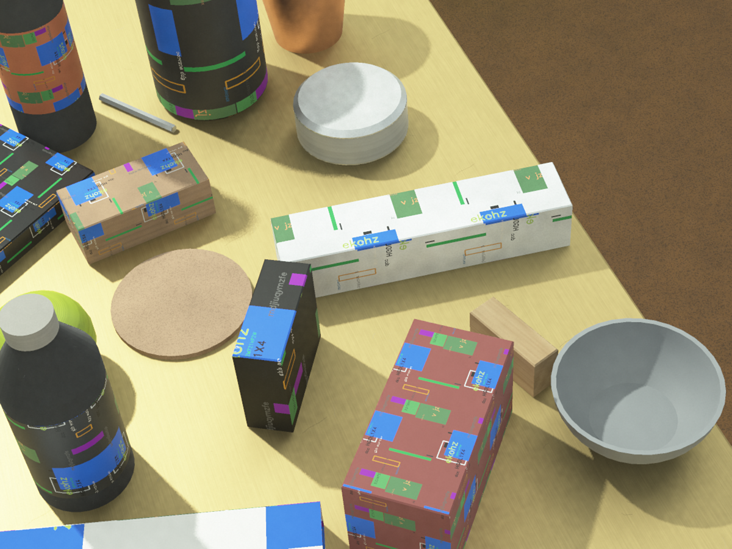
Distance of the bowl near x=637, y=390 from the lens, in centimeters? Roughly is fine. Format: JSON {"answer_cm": 86}
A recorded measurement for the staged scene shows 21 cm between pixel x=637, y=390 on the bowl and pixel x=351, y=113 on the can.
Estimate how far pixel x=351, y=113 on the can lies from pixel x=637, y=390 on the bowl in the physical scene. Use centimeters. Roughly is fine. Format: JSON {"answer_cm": 21}
